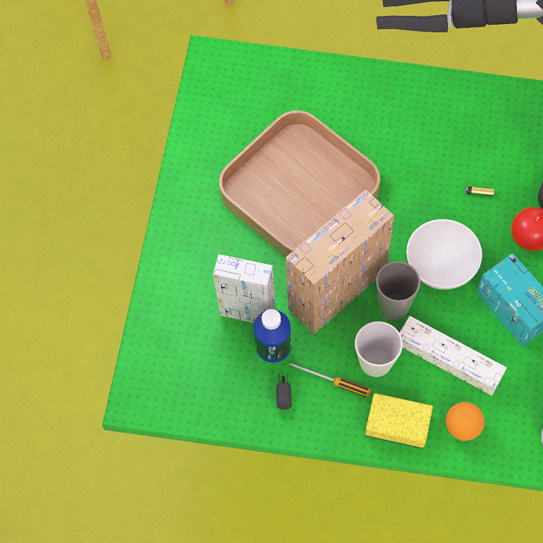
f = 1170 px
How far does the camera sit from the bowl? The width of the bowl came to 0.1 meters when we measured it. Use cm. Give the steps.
Real size = 10.0 cm (as stated)
Endpoints: (417, 272), (473, 233)
Size in pixels = √((473 - 417)² + (272 - 233)²) = 68 px
Depth = focal length × real size / size in pixels = 1170 × 10.0 / 68 = 172.1 cm
